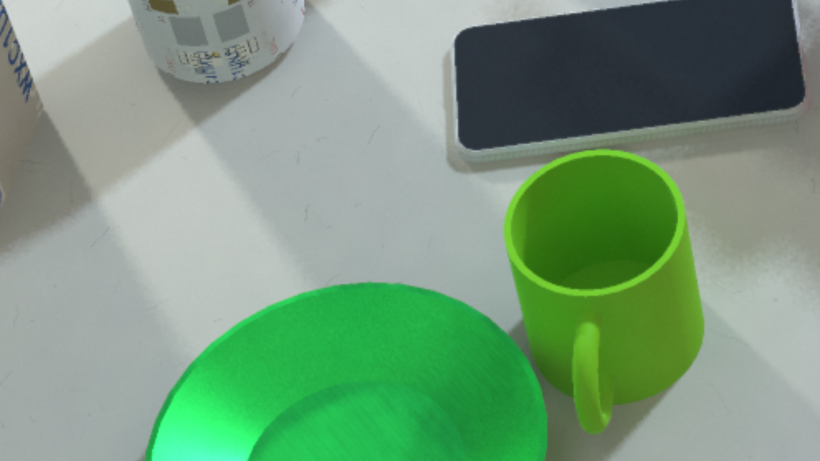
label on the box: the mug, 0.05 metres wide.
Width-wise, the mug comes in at 0.05 metres.
